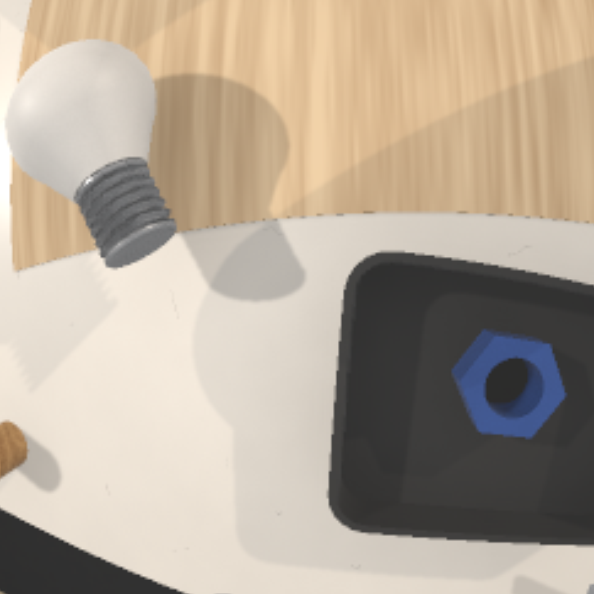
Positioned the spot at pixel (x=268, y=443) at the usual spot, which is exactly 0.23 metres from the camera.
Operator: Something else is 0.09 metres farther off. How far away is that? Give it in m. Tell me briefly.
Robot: That would be 0.32 metres.
